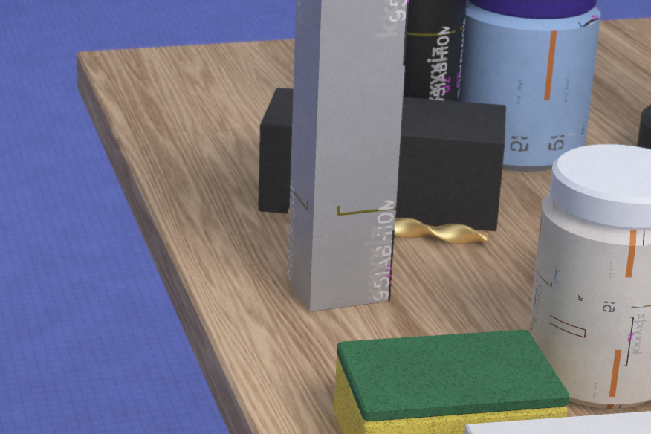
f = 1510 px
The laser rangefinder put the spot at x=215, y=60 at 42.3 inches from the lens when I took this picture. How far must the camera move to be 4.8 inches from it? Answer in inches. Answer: 37.5 inches
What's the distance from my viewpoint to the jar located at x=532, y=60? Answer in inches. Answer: 34.4 inches
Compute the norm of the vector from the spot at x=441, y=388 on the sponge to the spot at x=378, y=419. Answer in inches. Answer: 1.2 inches
